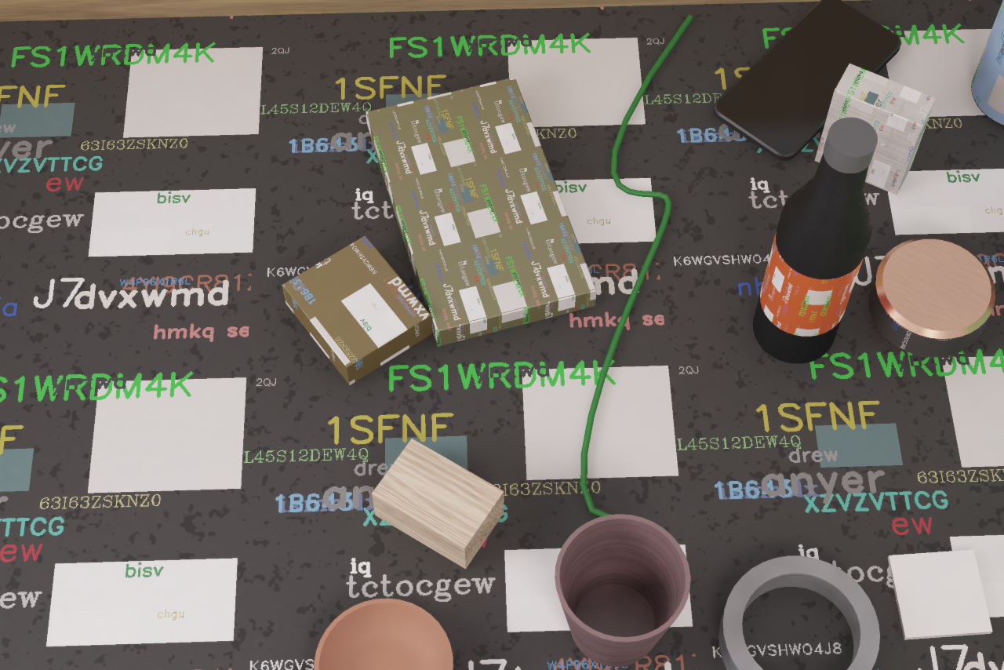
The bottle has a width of 5.8 centimeters.
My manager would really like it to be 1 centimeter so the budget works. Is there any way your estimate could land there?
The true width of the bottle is 5.8 centimeters.
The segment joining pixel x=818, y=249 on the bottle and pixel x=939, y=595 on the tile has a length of 24.5 centimeters.
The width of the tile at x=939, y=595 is 5.8 centimeters.
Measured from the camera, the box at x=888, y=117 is 119.6 centimeters away.
